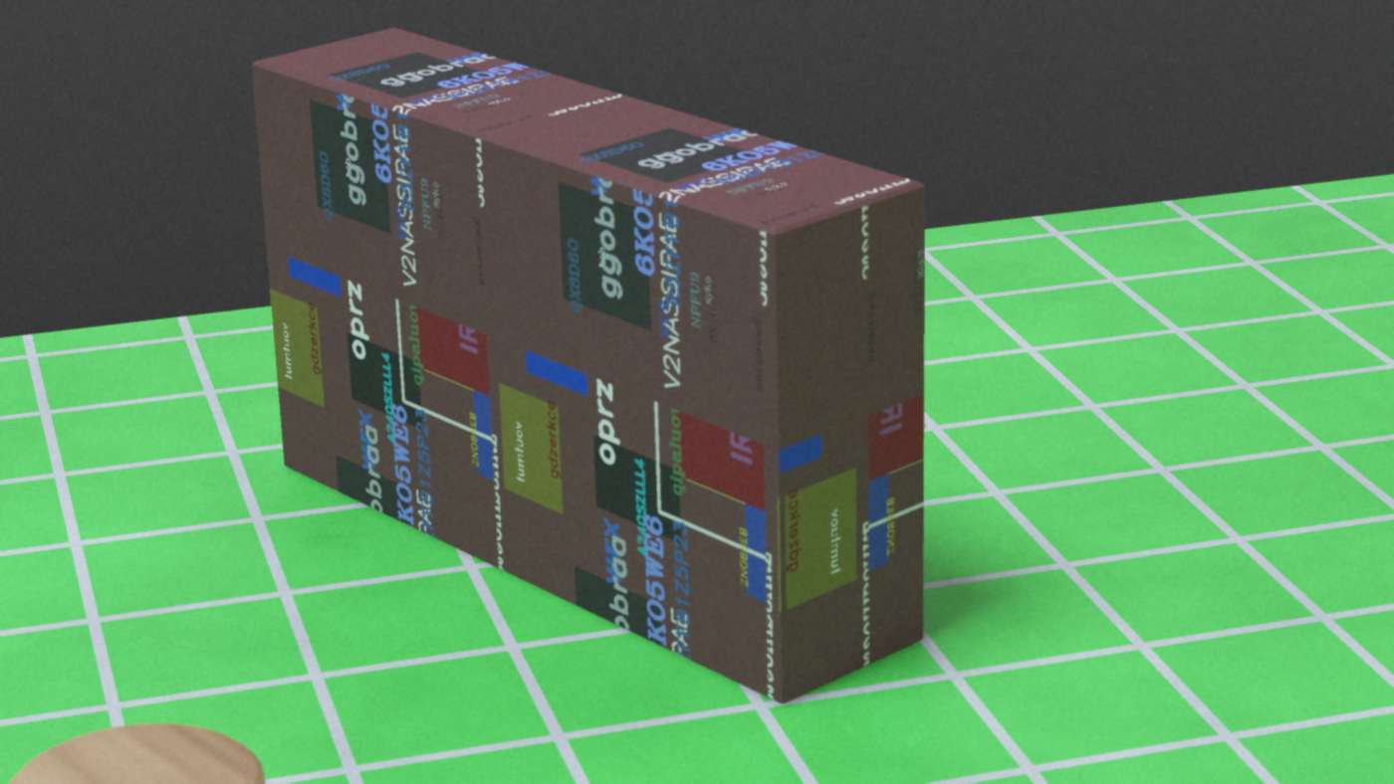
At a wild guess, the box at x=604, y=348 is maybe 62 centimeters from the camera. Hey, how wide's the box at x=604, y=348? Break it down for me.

Distance ≈ 62.9 cm
Endpoints: (520, 578), (659, 105)
Size in pixels = √((659 − 520)² + (578 − 105)²) = 493 px
Focal length ≈ 3040 px
Actual size = distance × size in pixels ÷ focal length = 62.9 × 493 ÷ 3040 = 10.2 cm
